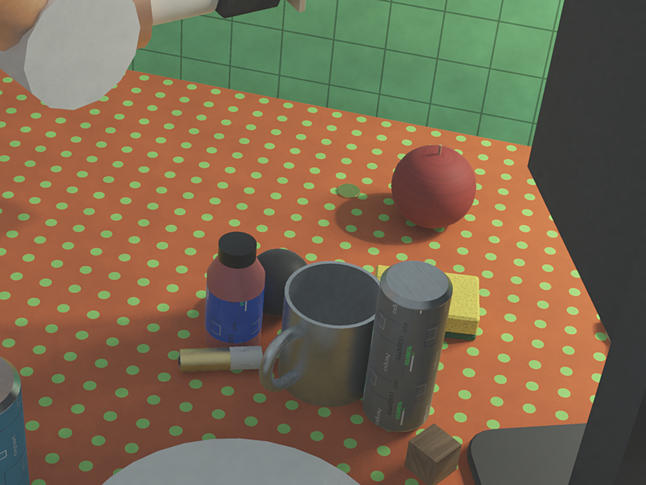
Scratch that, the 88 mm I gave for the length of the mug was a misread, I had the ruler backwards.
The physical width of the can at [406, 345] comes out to 52 mm.
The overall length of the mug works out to 112 mm.
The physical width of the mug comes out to 70 mm.
